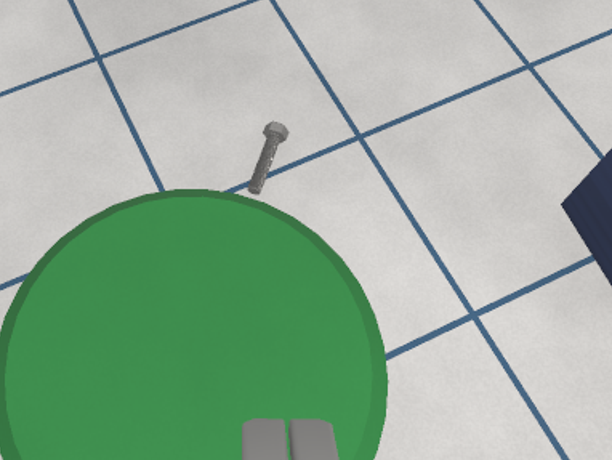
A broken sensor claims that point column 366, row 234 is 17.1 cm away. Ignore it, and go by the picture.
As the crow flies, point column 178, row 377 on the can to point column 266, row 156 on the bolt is 7.9 cm.
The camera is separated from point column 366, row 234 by 21.6 cm.
